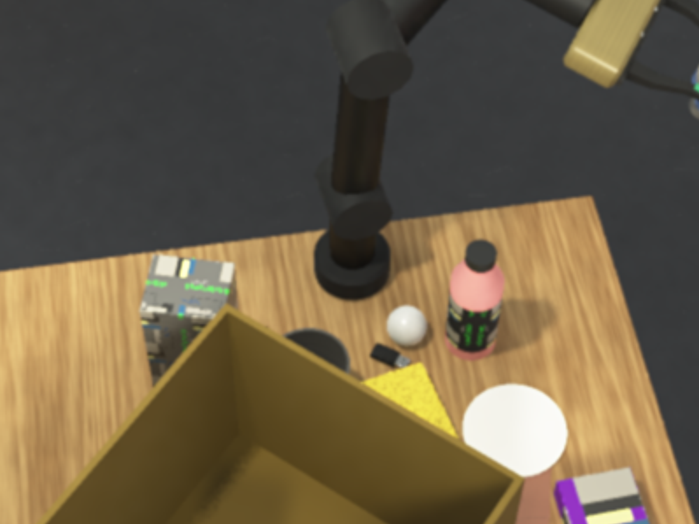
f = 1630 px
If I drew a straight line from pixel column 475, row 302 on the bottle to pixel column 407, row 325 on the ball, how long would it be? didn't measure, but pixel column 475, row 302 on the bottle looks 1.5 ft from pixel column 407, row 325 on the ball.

0.3 ft.

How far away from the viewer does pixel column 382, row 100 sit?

4.8 ft.

